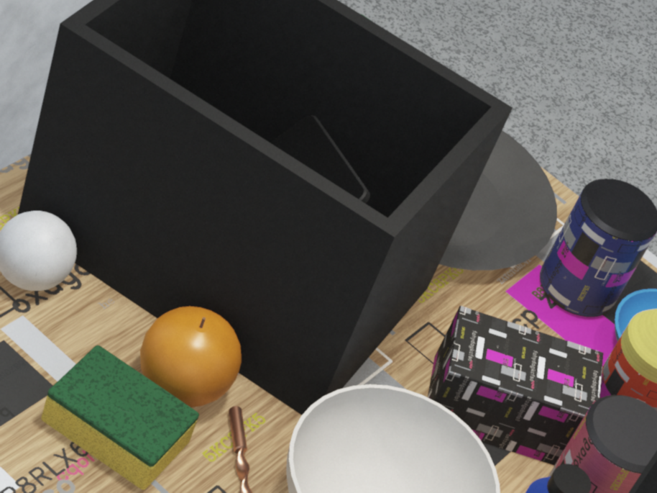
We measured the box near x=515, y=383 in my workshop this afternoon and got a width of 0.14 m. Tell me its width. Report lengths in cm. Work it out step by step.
Real span = 14.0 cm (as stated)
There's nothing to calculate: the width is 14.0 cm.
